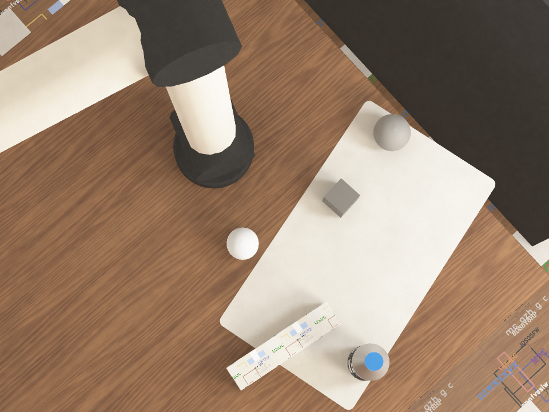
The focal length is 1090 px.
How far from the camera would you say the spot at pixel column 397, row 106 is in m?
Approximately 2.95 meters.
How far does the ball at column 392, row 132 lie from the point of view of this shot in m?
1.93 meters, roughly.
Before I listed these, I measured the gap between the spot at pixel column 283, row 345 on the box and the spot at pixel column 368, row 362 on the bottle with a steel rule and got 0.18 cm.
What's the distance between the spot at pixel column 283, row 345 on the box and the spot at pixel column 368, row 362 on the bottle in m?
0.18 cm can't be right. It looks like about 0.18 meters.
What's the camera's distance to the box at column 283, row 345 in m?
The camera is 1.89 meters from the box at column 283, row 345.
